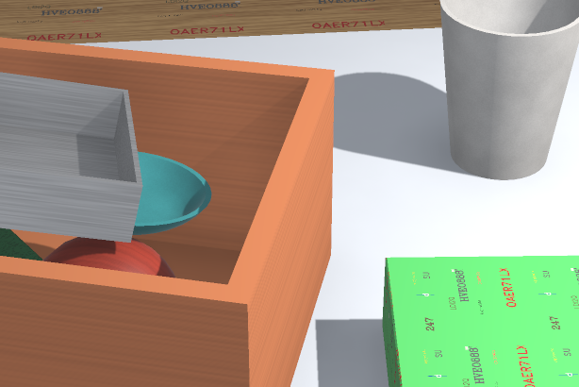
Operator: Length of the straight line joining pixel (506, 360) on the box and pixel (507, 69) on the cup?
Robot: 21.6cm
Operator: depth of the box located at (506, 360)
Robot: 66.7cm
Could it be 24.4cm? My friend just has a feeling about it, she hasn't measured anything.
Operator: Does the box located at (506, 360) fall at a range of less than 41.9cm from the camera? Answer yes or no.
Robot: no
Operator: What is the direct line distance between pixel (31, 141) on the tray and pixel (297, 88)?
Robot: 14cm
